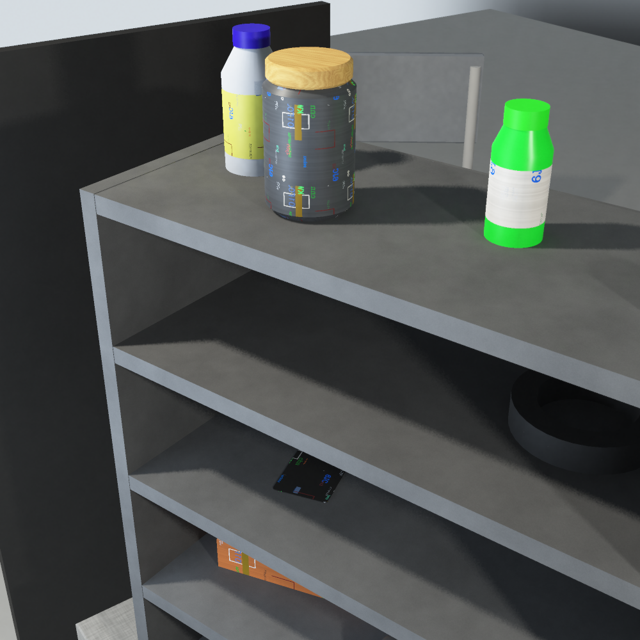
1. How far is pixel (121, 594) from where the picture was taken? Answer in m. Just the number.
1.535
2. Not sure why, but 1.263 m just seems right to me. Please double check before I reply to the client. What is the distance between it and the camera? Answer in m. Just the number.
1.535
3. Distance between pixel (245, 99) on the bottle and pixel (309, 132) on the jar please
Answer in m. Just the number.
0.111
